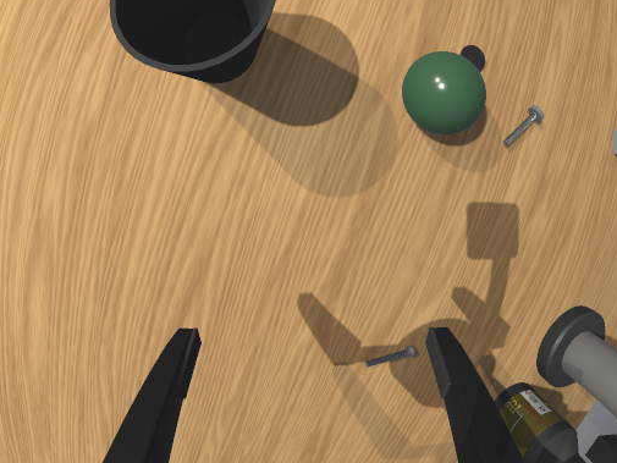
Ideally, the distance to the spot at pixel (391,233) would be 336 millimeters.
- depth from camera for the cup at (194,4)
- The z-distance from the camera to the cup at (194,4) is 199 millimeters.
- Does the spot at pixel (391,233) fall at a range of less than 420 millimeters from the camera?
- Yes
